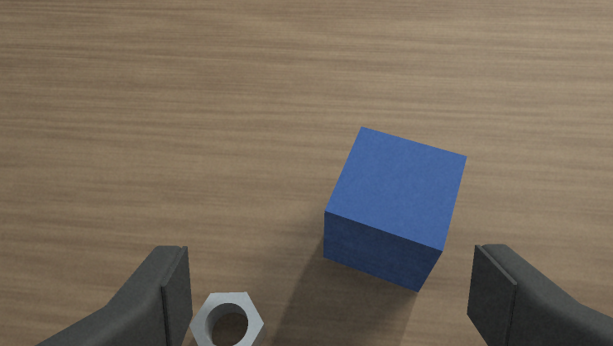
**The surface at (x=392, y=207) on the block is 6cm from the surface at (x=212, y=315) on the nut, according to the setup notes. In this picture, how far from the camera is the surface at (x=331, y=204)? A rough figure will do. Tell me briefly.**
11cm.

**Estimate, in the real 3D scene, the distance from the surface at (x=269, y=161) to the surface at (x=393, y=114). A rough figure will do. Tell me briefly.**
5cm

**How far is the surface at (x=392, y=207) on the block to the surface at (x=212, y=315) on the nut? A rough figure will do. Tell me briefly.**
6cm

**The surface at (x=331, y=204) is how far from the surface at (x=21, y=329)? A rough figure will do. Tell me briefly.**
10cm

